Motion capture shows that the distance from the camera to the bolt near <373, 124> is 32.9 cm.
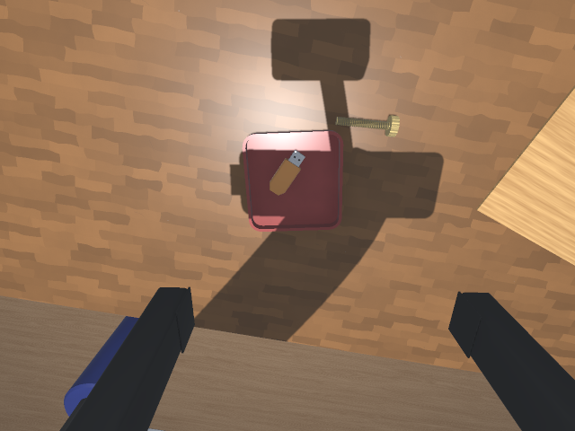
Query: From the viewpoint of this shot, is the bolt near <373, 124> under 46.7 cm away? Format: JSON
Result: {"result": true}
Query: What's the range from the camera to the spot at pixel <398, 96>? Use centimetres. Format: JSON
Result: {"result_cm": 33.3}
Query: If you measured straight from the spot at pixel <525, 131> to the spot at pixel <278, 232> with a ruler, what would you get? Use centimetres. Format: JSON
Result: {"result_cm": 29.8}
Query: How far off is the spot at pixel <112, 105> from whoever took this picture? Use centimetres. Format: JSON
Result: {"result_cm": 34.1}
